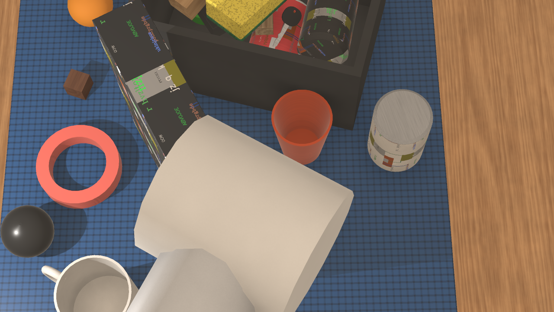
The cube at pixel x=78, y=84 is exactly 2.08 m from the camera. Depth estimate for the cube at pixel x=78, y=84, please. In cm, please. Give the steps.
Depth ≈ 208.0 cm (given)
So the depth is 208.0 cm.
